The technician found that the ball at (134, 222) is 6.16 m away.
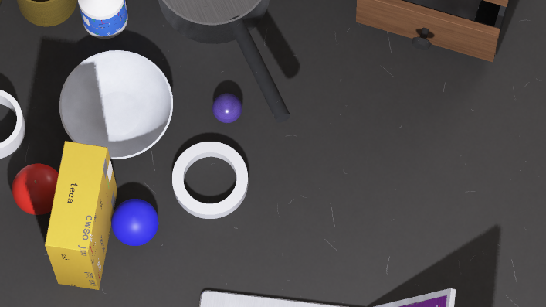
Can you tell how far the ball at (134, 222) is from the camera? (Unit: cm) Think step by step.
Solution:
Distance from the camera: about 616.0 cm (your figure)
So the depth is 616.0 cm.
